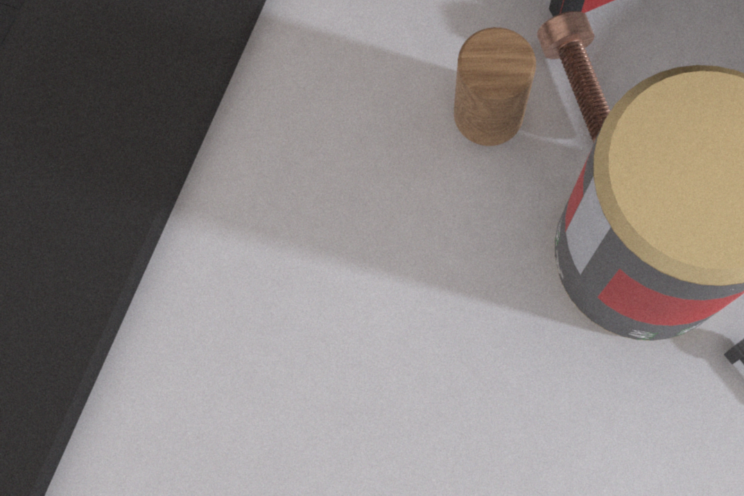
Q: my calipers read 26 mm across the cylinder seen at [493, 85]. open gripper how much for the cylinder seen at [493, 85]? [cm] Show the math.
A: Actual size: about 2.6 cm (as stated)
So the width is 2.6 cm.
